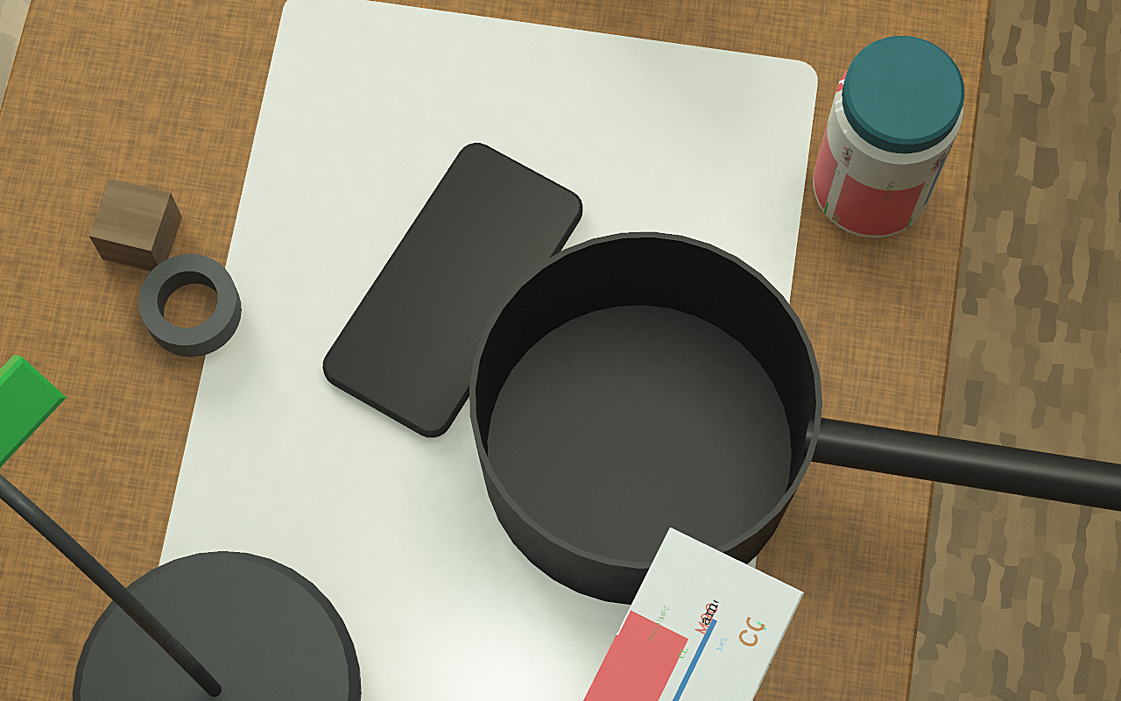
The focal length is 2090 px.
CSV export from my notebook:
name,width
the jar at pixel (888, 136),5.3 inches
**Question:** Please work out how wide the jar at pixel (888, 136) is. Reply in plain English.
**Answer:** 5.3 inches

